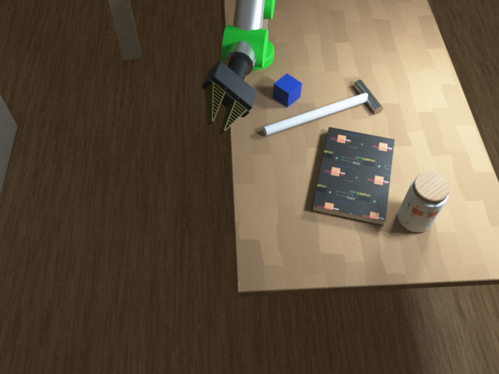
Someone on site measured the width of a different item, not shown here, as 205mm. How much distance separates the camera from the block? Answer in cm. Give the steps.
True span ≈ 8.0 cm
Edges: (275, 82), (298, 98)
Span in the image = √((298 − 275)² + (98 − 82)²) = 28 px
Focal length ≈ 520 px
Depth = focal length × true span ÷ span in the image = 520 × 8.0 ÷ 28 = 148.6 cm
